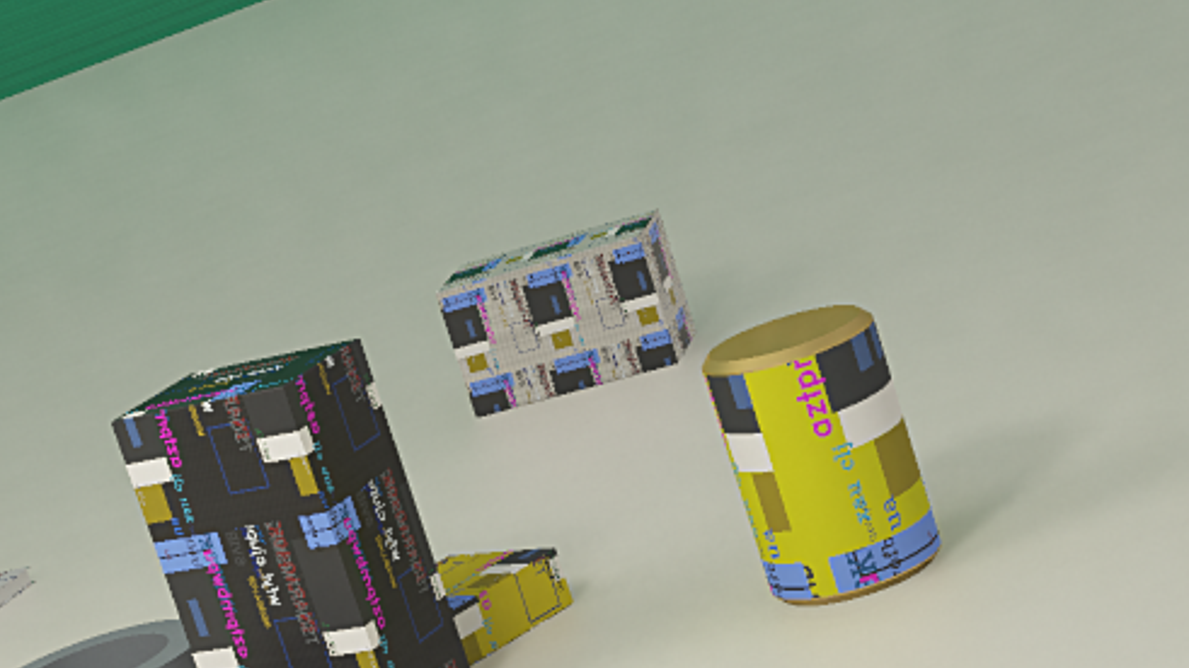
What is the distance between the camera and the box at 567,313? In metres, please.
2.2 metres
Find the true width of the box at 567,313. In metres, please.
0.08 metres
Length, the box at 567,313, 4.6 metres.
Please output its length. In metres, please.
Roughly 0.13 metres. The 4.6 metres figure must have the wrong number or unit.
